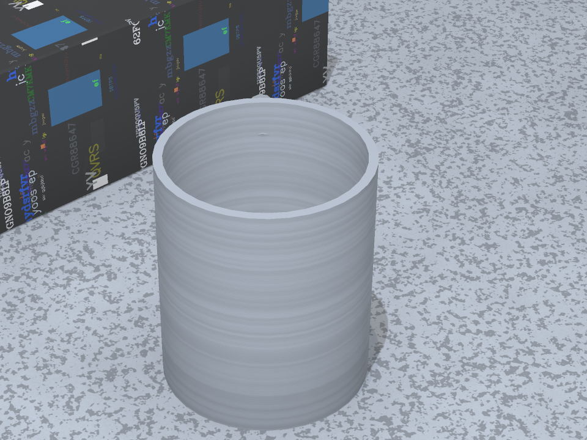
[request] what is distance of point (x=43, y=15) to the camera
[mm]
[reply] 554 millimeters
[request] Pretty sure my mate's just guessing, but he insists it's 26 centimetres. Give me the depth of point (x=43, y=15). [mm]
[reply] 554 millimeters
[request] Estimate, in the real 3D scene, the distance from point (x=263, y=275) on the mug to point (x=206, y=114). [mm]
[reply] 65 millimeters
